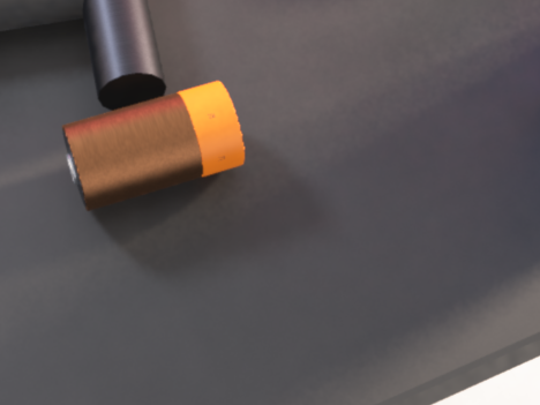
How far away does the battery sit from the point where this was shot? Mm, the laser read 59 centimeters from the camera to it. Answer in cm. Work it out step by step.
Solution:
Distance: about 59.0 cm (your figure)
So the depth is 59.0 cm.
